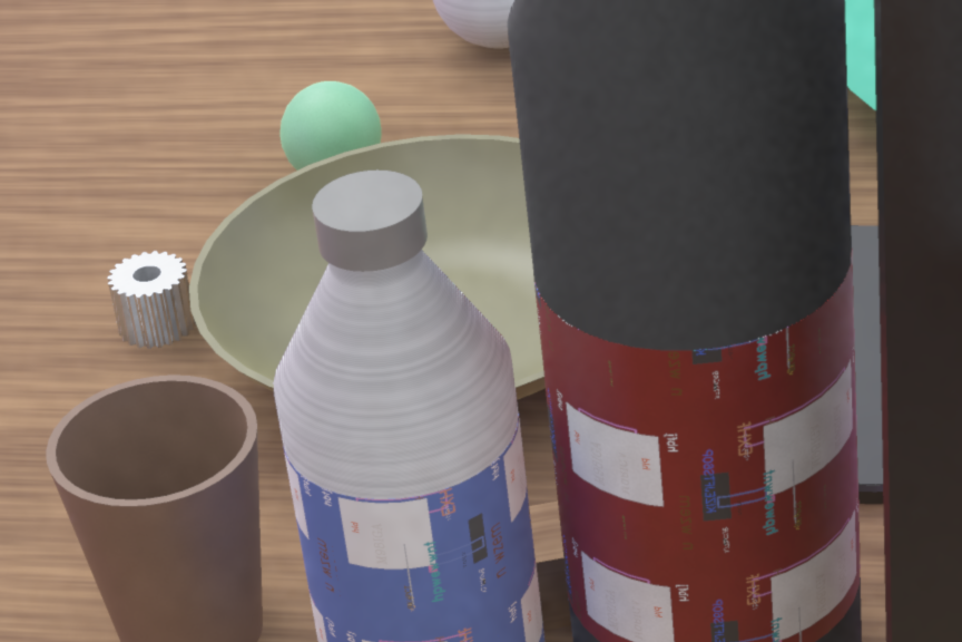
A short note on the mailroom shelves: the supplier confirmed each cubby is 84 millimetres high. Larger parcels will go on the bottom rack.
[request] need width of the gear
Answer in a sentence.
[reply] I'd estimate 28 millimetres.
